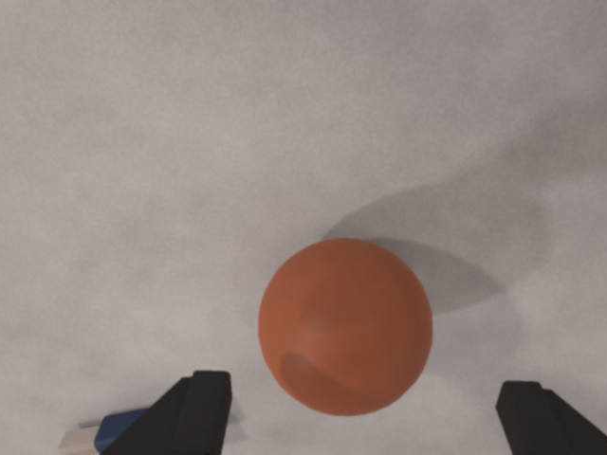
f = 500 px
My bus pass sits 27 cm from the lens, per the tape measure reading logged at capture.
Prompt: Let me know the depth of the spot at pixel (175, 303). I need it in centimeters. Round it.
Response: Roughly 15 cm.

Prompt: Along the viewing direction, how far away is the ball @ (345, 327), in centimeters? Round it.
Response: It's roughly 10 cm from the lens.

